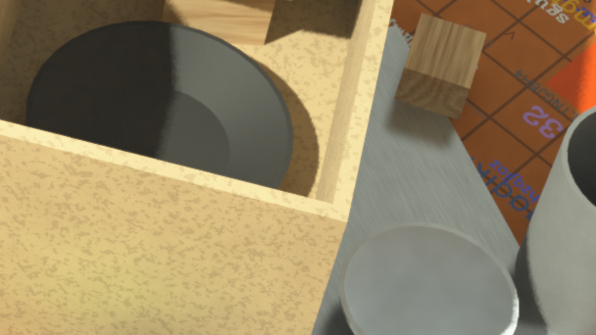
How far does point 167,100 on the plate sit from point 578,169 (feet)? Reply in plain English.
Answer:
Approximately 0.7 ft.
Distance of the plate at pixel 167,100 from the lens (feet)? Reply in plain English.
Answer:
I'd estimate 5.4 ft.
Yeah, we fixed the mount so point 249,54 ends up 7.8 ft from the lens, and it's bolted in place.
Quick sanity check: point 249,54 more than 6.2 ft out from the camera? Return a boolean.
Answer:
True
